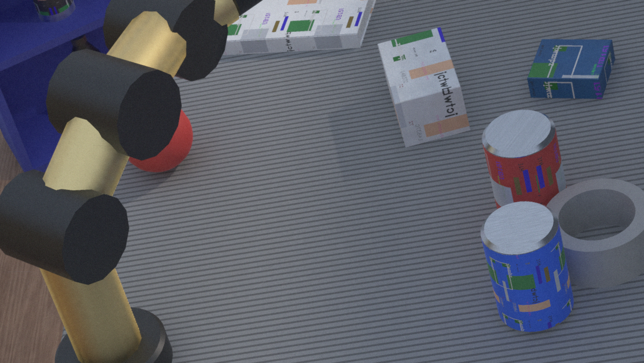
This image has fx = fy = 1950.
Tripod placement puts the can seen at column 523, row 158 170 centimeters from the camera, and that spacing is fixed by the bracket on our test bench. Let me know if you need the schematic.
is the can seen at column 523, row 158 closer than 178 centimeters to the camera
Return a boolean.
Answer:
True
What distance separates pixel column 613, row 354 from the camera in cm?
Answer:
About 162 centimeters
